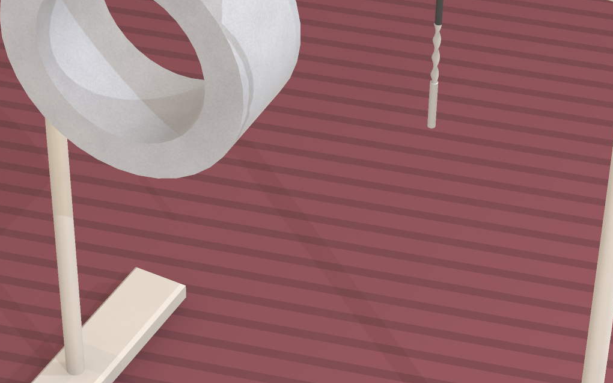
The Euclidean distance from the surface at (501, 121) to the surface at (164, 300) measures 251 mm.
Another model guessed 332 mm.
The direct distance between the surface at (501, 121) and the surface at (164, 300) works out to 251 mm.
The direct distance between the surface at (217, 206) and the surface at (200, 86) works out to 284 mm.
